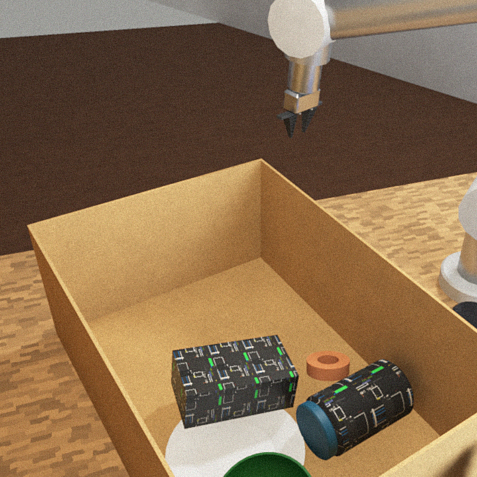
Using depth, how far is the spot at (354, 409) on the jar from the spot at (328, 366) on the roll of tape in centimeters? That's roughly 8.3cm.
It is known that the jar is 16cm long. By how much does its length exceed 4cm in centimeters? That would be 12cm.
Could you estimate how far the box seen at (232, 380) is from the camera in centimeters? The depth is 81.2cm.
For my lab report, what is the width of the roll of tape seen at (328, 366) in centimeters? 5.9cm
